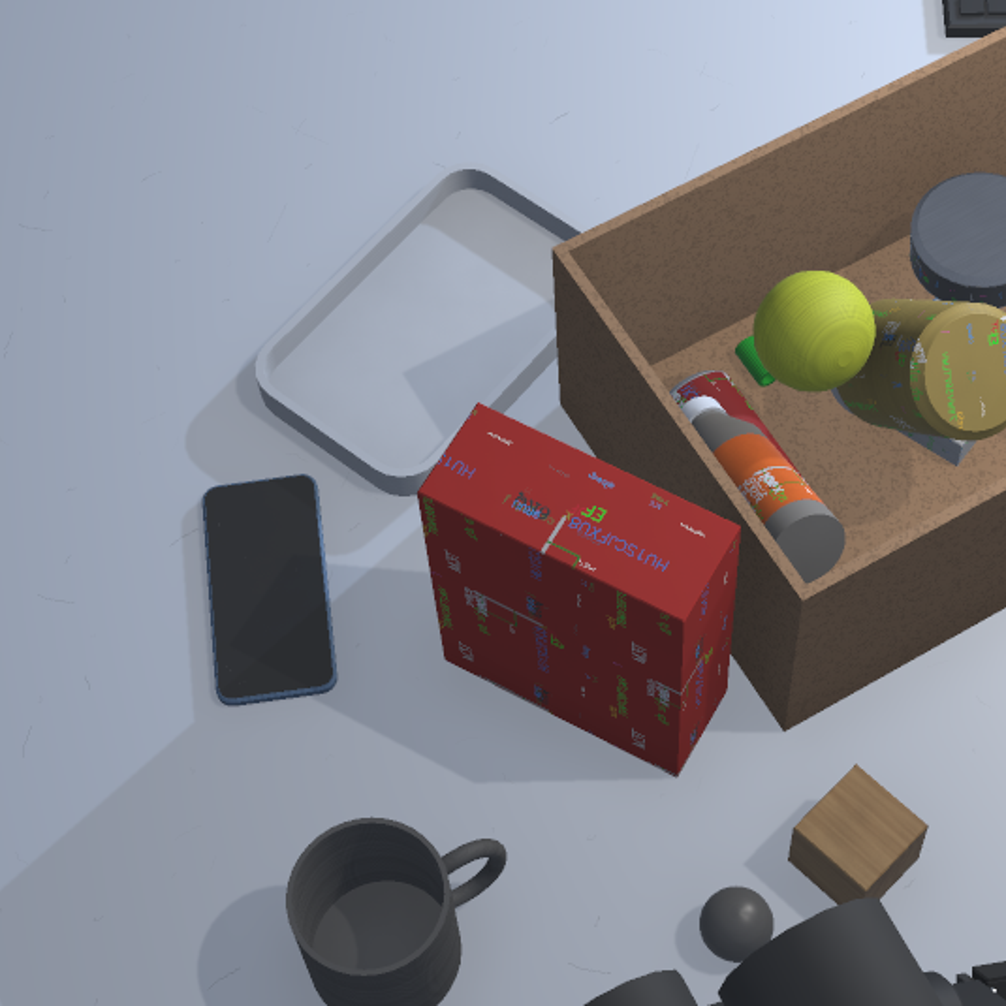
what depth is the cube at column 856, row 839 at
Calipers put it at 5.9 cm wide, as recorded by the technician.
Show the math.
True size = 5.9 cm (from the question)
Edge pixels: (816, 805), (897, 878)
Size in pixels = √((897 - 816)² + (878 - 805)²) = 109 px
Focal length ≈ 2300 px
Depth = focal length × true size / size in pixels = 2300 × 5.9 / 109 = 124.5 cm
